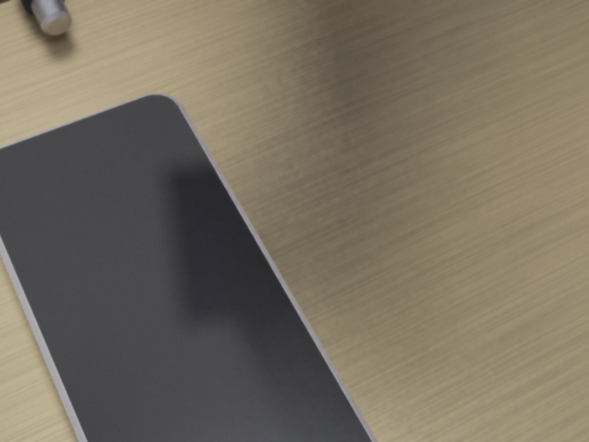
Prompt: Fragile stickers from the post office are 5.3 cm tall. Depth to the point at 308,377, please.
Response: Approximately 26.5 cm.

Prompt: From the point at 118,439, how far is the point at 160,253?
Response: It comes to 5.8 cm.

